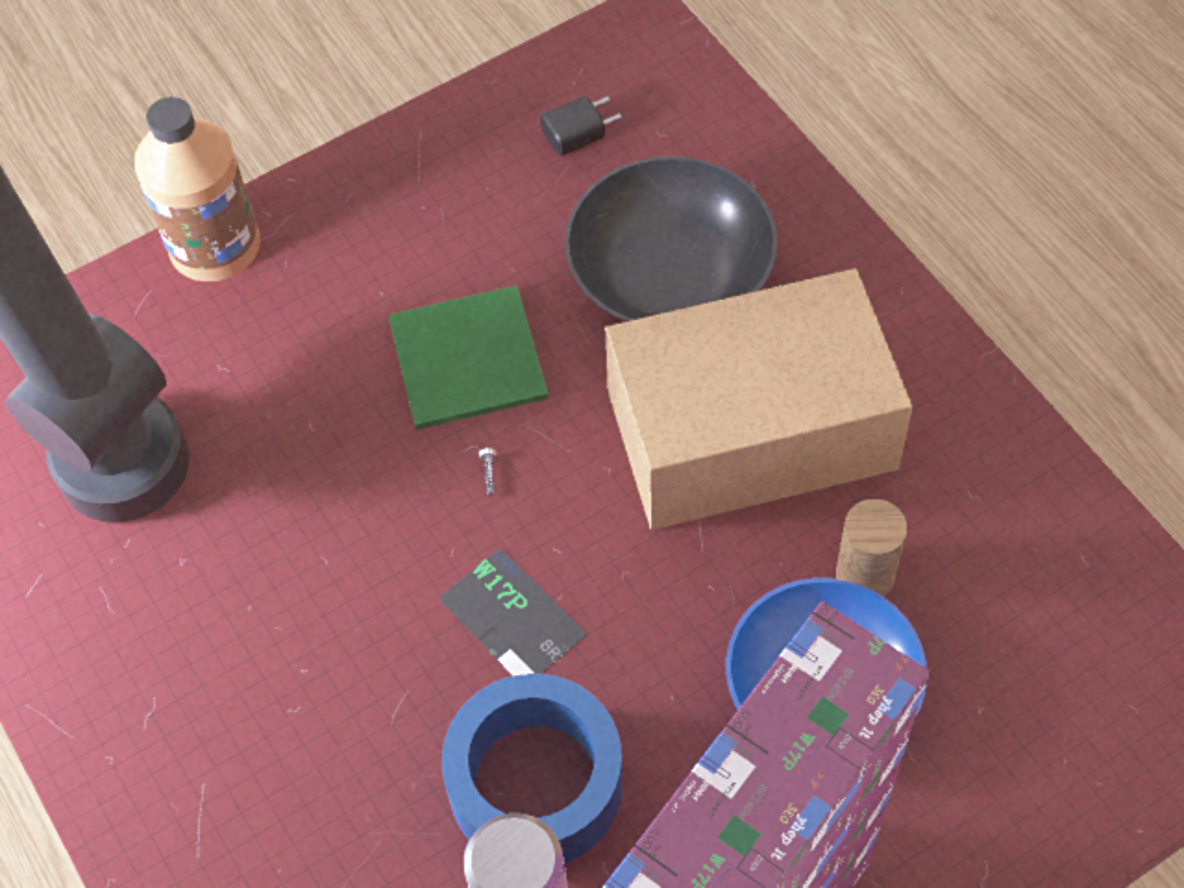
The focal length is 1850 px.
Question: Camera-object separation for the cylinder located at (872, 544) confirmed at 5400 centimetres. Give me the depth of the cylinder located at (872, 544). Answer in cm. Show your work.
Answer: 5400 centimetres can't be right, so I'll go by the picture.
Physical size ≈ 5.8 cm
Opposite edges: (861, 585), (882, 499)
Size in pixels = sqrt((882 - 861)^2 + (585 - 499)^2) = 89 px
Distance from the camera = focal length * physical size / size in pixels = 1850 * 5.8 / 89 = 120.6 cm
